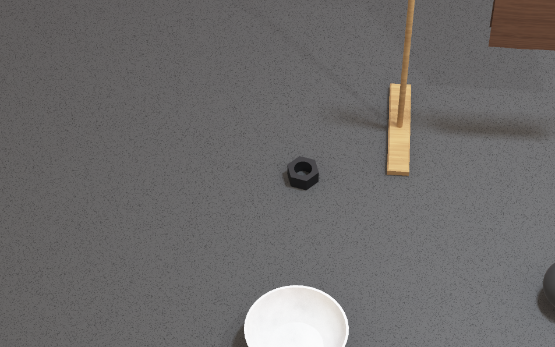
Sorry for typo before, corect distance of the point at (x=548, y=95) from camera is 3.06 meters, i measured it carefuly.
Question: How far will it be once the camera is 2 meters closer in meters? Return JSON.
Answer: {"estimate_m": 1.06}

